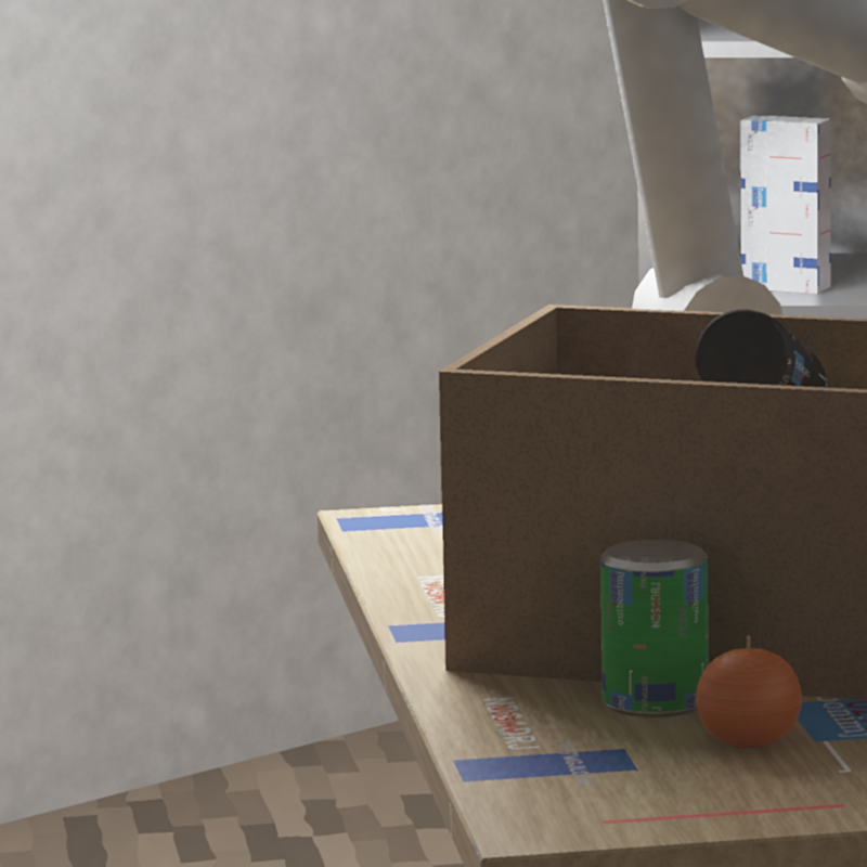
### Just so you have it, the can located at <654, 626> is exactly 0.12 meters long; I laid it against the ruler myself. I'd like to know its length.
0.12 meters

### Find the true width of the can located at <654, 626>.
0.07 meters

